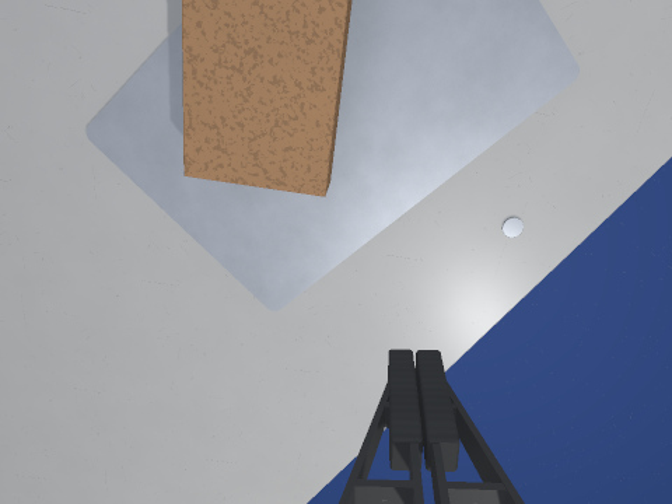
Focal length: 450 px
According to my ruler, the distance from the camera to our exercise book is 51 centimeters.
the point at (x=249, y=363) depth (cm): 50
